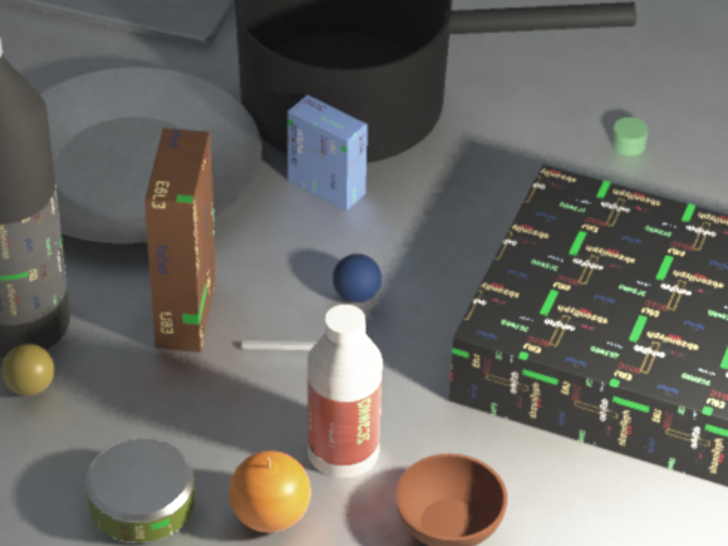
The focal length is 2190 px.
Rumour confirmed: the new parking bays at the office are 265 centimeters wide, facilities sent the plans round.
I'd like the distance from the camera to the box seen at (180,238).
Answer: 176 centimeters from the camera.
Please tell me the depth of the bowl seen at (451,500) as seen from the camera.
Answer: Approximately 174 centimeters.
